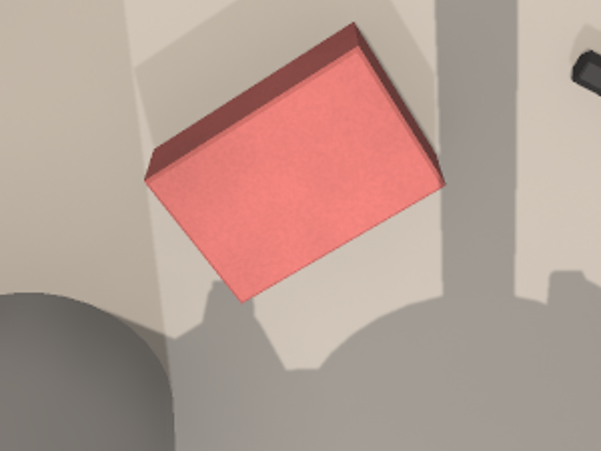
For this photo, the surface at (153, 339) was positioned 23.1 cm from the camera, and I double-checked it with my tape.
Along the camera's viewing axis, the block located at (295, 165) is 19.4 cm out.
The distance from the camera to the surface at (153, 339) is 23.1 cm.
